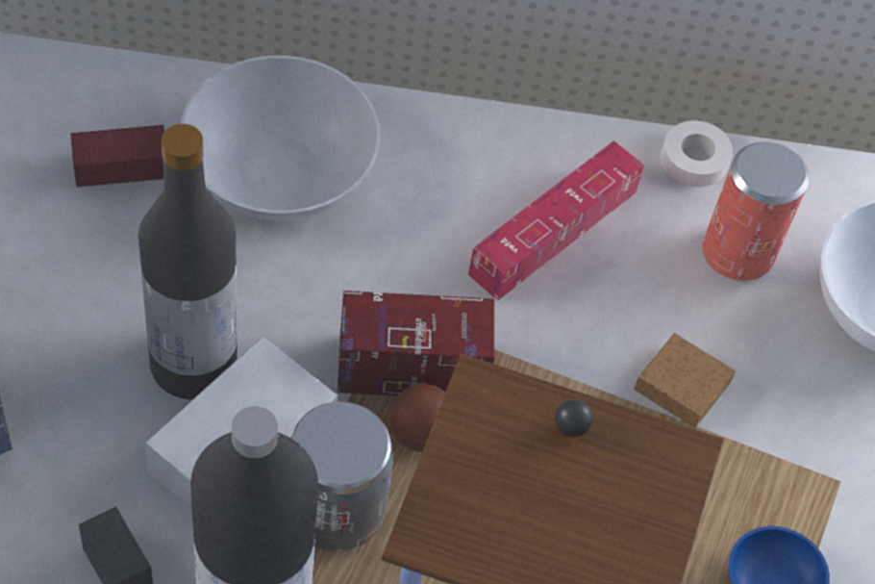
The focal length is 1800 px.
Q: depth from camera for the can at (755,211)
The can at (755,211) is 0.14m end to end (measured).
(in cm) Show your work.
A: Physical size ≈ 14.0 cm, as given
Edges: (730, 278), (780, 145)
Size in pixels = √((780 − 730)² + (278 − 145)²) = 142 px
Distance = focal length × physical size / size in pixels = 1800 × 14.0 / 142 = 177.5 cm
